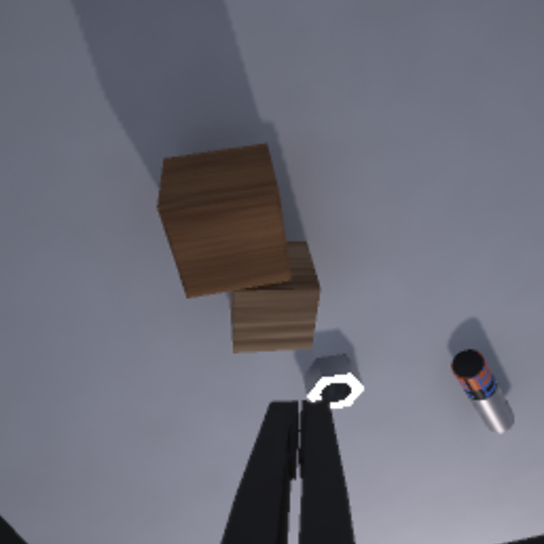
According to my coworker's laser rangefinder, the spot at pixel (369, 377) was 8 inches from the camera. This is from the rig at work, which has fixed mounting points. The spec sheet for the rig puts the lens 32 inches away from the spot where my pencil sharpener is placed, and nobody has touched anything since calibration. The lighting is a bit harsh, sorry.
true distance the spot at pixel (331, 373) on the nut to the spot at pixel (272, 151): 4 inches
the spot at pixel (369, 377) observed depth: 8 inches
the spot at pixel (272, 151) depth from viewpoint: 5 inches
